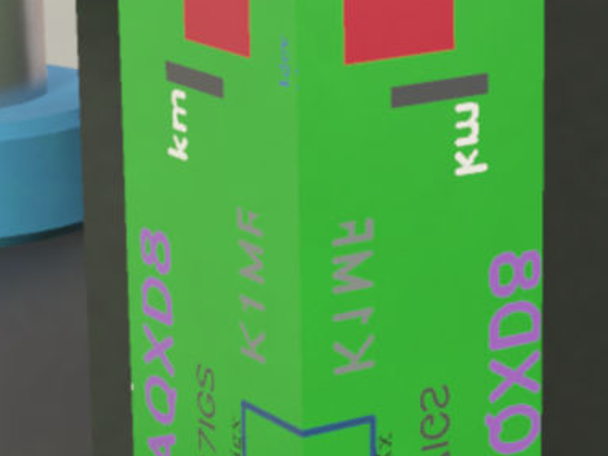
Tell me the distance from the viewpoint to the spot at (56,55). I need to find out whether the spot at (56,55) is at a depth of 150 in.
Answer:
Somewhere near 137.6 in.
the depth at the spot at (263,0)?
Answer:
The spot at (263,0) sits about 12.5 in away.
